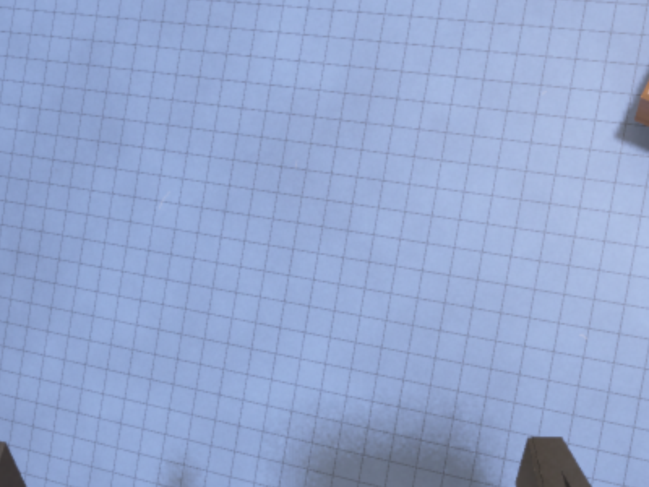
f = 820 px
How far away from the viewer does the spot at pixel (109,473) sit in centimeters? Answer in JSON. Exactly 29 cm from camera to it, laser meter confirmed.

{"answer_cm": 29}

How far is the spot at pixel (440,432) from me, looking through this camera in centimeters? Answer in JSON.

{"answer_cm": 25.6}

